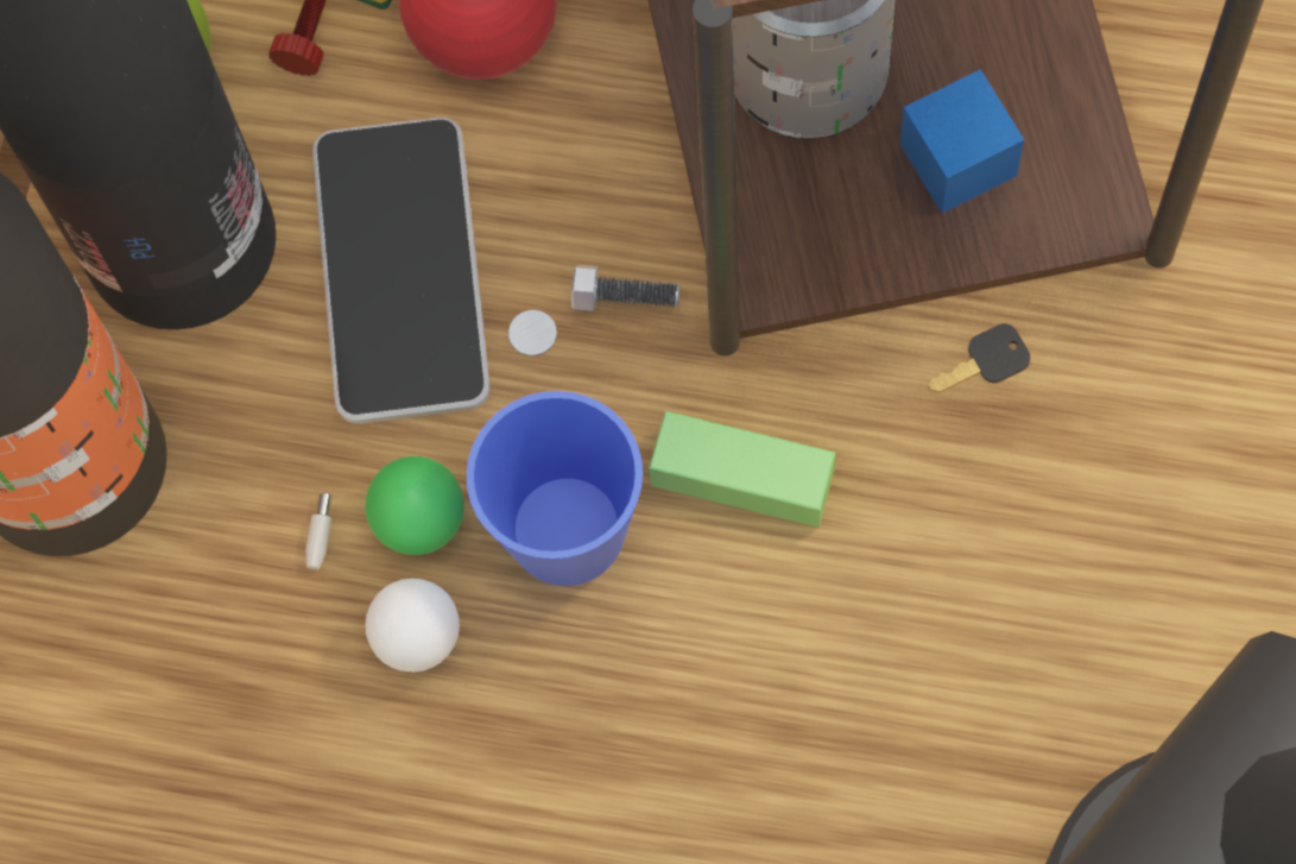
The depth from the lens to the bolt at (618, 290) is 1.28 metres.
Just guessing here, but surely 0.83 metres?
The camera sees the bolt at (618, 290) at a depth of 1.28 metres.
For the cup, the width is 0.08 metres.
